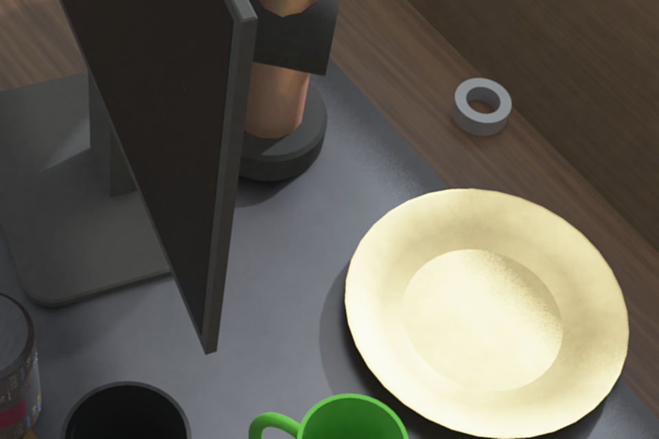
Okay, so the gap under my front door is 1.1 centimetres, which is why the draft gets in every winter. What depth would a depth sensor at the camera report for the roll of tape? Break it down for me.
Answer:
Physical span ≈ 5.1 cm
Endpoints: (453, 97), (507, 115)
Apparent span = √((507 − 453)² + (115 − 97)²) = 57 px
Focal length ≈ 1350 px
Depth = focal length × physical span / apparent span = 1350 × 5.1 / 57 = 120.8 cm
